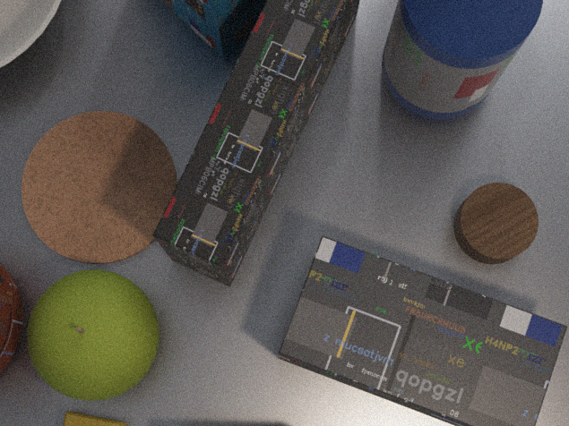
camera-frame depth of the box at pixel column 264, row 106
About 509 mm
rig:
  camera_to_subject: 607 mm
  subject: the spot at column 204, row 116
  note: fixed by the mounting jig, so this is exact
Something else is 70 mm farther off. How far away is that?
677 mm
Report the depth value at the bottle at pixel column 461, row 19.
About 484 mm
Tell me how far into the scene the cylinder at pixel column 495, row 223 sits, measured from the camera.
About 572 mm
